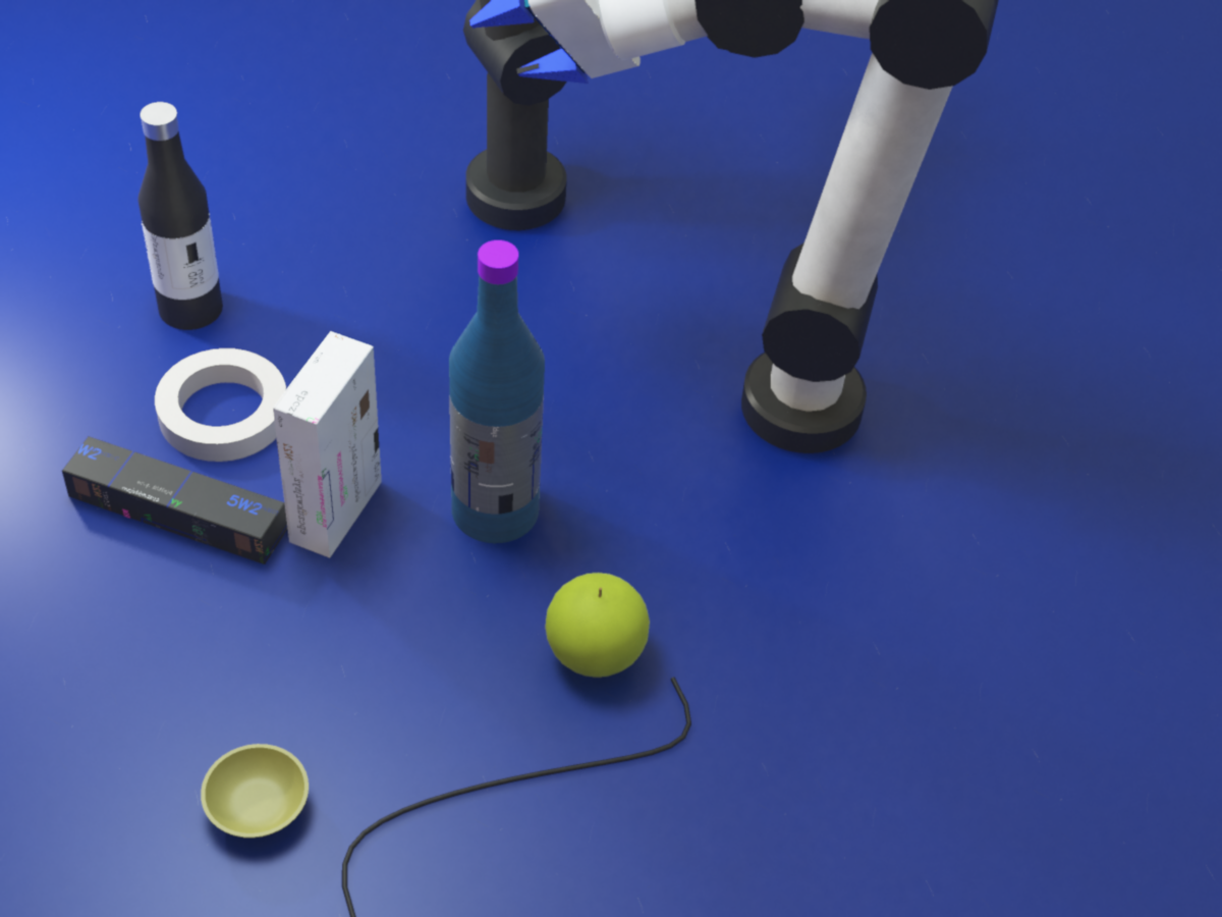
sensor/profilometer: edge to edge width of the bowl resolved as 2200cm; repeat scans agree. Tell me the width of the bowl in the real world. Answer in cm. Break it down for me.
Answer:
2200cm can't be right, so I'll go by the picture.
Distance ≈ 137.8 cm
Opposite edges: (201, 790), (308, 790)
Apparent size = 308 − 201 = 107 px
Focal length ≈ 1830 px
Physical size = distance × apparent size ÷ focal length = 137.8 × 107 ÷ 1830 = 8.1 cm
